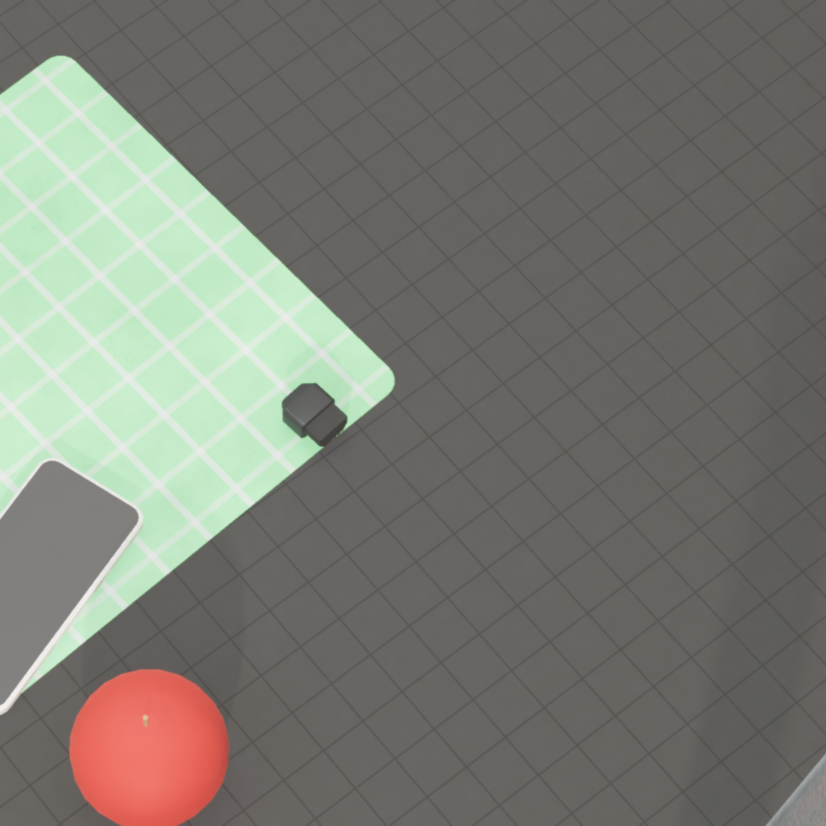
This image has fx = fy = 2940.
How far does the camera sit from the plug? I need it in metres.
1.61 m
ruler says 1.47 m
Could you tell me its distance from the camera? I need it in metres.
1.47 m
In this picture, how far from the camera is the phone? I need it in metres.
1.44 m
